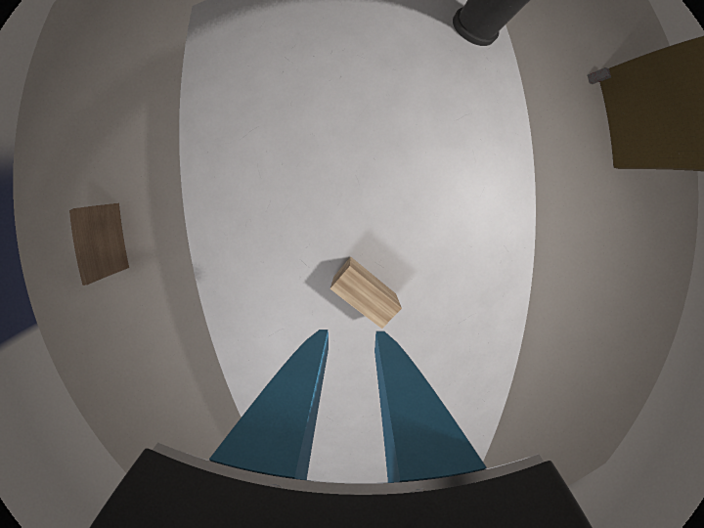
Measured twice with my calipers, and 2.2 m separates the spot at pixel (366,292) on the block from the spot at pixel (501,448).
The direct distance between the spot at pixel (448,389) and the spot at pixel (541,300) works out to 1.165 m.
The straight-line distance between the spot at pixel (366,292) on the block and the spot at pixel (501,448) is 2.2 m.
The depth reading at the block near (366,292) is 0.317 m.
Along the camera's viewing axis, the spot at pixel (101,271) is 0.951 m out.
